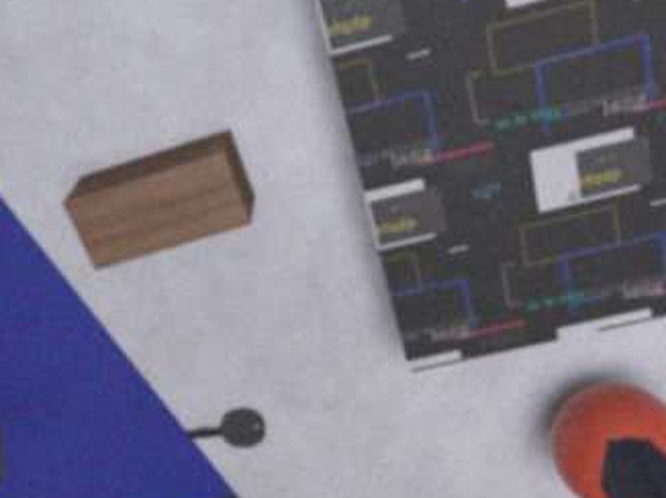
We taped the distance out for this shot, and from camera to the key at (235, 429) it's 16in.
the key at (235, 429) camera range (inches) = 16
